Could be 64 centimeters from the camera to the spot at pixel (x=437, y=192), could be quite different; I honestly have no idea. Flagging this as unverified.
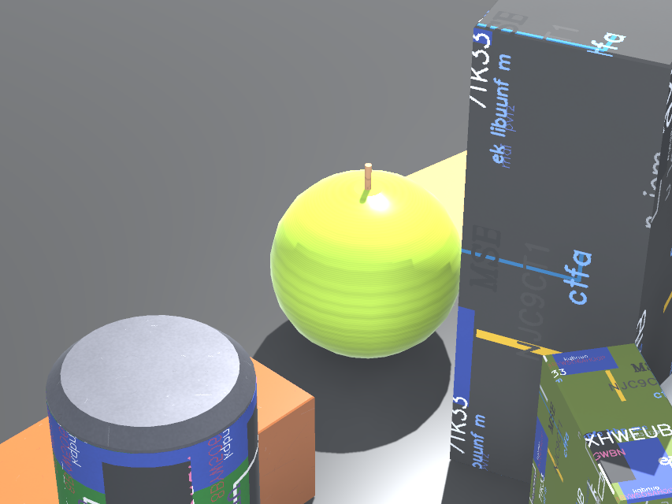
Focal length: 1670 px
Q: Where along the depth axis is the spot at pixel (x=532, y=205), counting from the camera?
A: 52 centimeters.
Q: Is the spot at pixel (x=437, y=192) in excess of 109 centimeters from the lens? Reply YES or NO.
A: NO.
